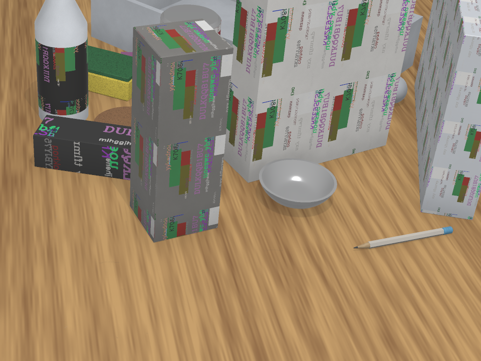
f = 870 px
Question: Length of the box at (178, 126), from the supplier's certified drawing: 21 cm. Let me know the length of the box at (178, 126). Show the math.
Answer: Physical size = 21.0 cm (as stated)
So the length is 21.0 cm.
